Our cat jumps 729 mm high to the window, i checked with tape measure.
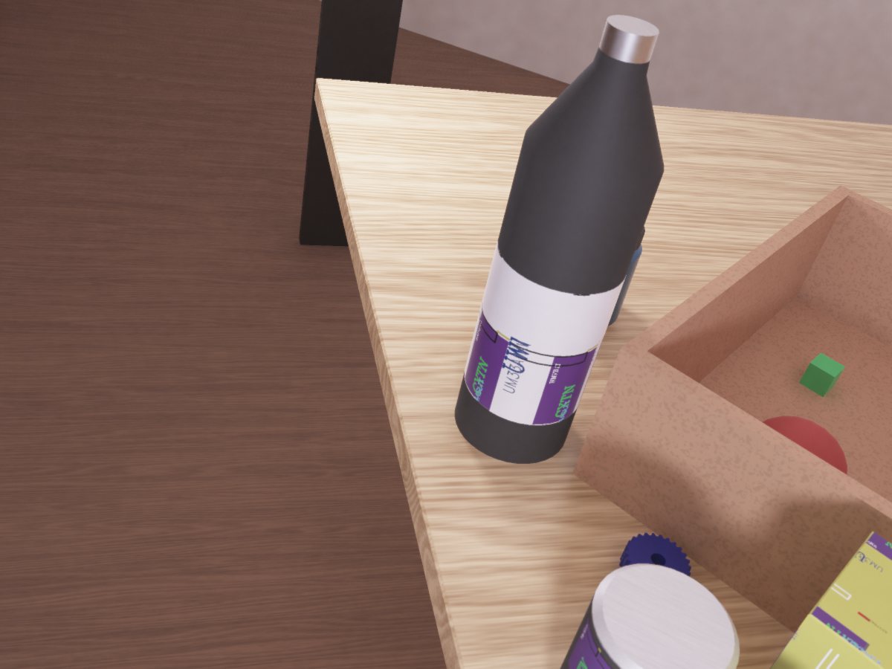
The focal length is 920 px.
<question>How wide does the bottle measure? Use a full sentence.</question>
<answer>The physical width of the bottle comes out to 85 mm.</answer>
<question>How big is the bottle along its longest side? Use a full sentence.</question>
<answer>Along its longest axis, the bottle measures 315 mm.</answer>
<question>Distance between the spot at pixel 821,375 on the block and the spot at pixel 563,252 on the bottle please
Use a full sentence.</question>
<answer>From the spot at pixel 821,375 on the block to the spot at pixel 563,252 on the bottle it is 352 mm.</answer>
